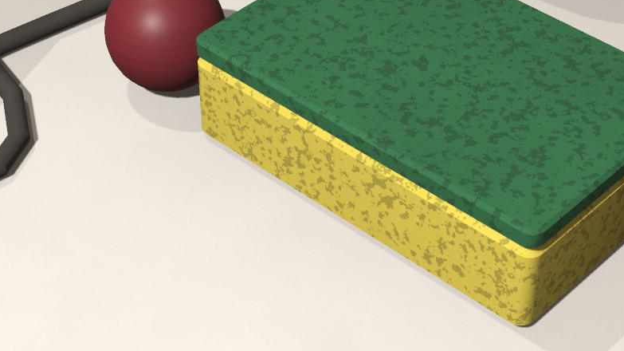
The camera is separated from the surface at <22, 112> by 402 millimetres.
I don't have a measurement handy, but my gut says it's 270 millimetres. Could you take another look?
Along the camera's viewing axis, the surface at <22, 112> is 402 millimetres out.
